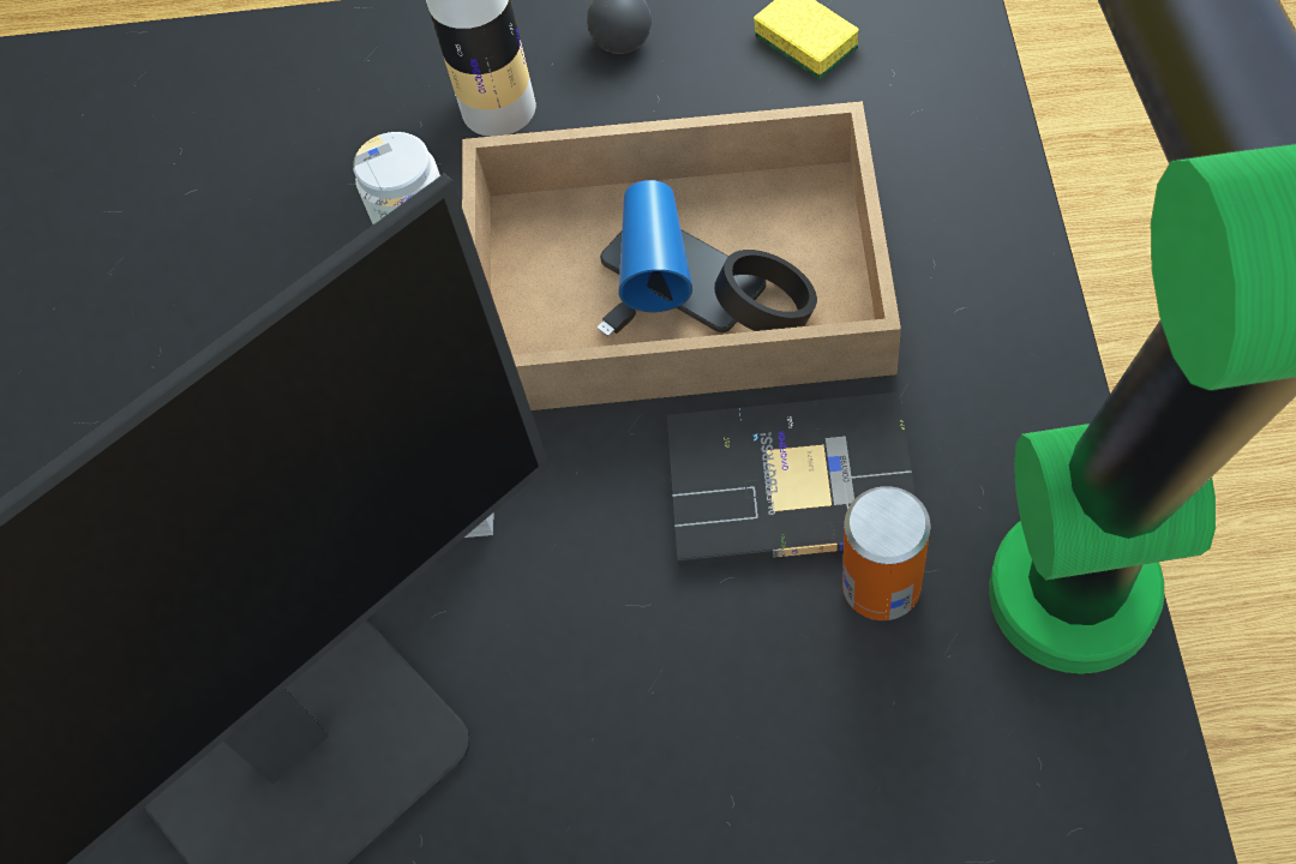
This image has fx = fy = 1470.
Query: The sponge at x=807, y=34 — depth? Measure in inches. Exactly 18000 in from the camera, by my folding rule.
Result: About 59.1 in, going by the photo. Is 18000 in a typo?
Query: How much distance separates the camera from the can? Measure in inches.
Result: It's 43.8 in away.
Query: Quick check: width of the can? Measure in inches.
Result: 2.5 in
